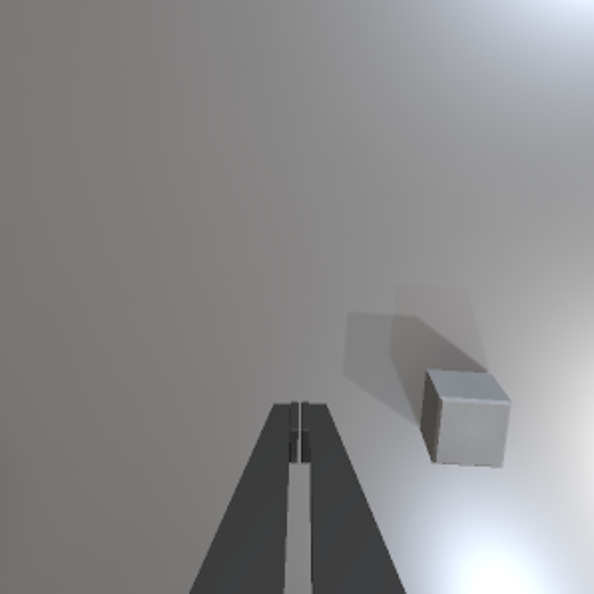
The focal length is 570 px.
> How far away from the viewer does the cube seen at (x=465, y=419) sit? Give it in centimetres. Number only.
26.2
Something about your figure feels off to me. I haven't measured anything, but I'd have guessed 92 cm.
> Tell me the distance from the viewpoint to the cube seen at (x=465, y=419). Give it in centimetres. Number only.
26.2
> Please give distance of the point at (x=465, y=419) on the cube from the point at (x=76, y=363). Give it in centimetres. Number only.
18.8
